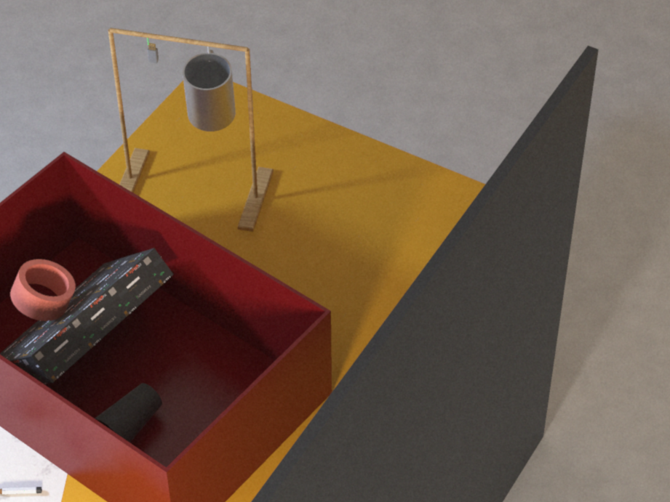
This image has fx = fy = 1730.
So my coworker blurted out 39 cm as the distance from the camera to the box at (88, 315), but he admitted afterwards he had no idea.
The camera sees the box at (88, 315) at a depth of 288 cm.
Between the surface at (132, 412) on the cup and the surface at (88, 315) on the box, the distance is 18 cm.
